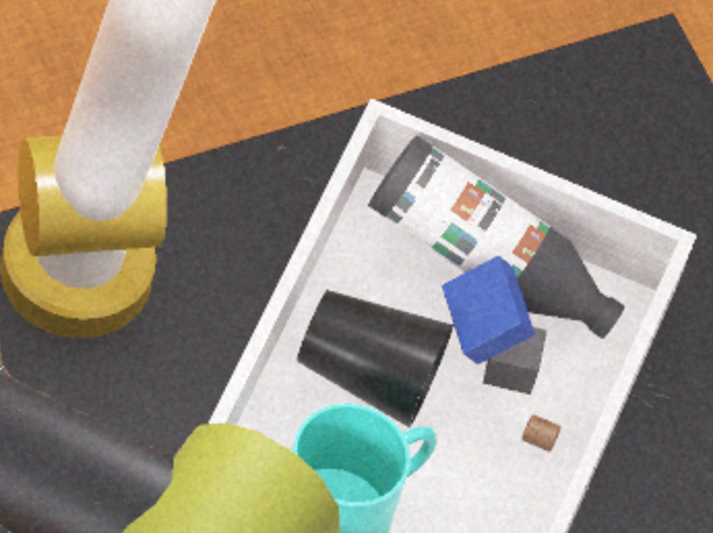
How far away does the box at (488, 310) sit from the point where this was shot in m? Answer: 3.58
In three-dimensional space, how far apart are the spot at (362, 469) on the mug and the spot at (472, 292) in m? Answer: 0.15
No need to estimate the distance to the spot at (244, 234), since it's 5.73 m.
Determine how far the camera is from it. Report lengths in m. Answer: 5.73
